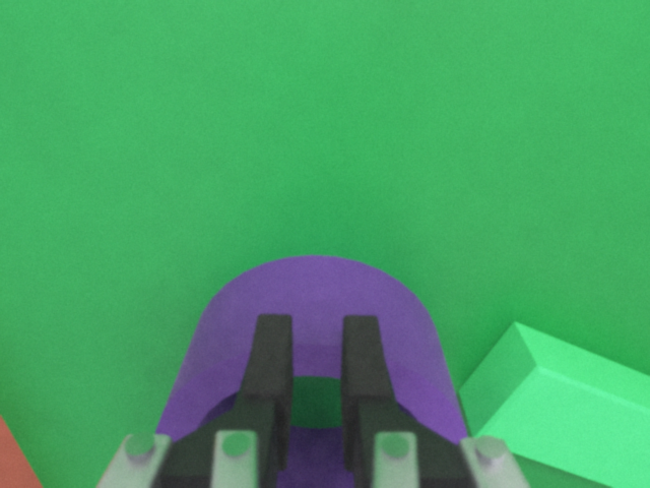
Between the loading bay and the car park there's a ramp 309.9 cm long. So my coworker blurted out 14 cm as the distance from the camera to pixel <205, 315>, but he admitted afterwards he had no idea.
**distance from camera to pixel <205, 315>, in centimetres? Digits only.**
17.1

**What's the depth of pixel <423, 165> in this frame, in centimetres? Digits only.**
15.6

